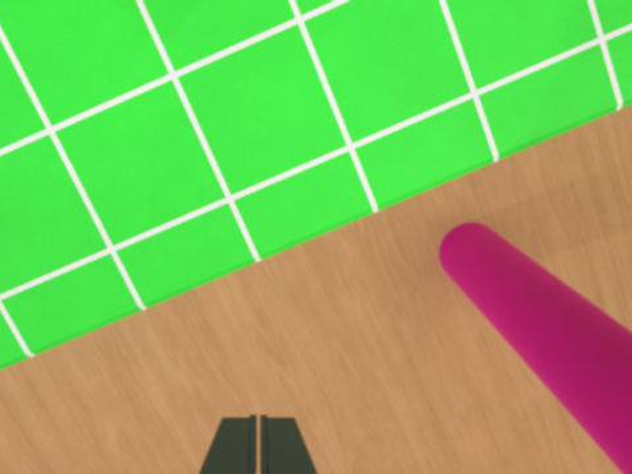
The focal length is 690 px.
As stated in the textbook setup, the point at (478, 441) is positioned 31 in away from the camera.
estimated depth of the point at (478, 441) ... 31 in
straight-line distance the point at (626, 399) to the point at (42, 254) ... 13.3 in
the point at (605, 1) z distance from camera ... 5 in
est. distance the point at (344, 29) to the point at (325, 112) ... 0.6 in
